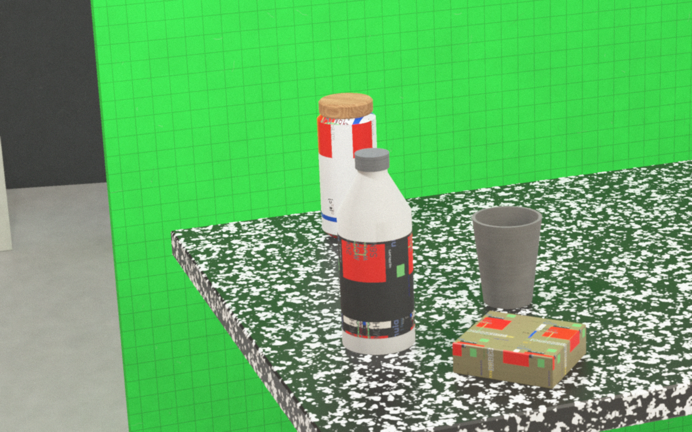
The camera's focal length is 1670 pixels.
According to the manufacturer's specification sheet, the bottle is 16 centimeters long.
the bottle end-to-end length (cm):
16
